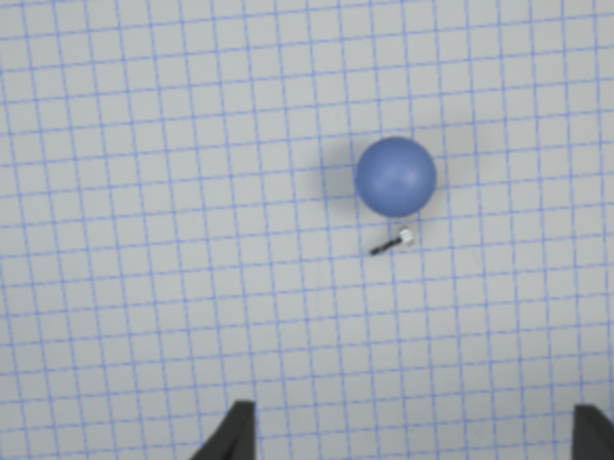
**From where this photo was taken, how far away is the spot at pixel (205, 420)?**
19.1 inches.

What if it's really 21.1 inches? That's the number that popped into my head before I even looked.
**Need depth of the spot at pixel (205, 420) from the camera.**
19.1 inches.

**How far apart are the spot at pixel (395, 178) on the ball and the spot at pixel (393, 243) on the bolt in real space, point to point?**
2.6 inches.

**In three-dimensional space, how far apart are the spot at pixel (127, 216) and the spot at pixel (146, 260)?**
1.3 inches.

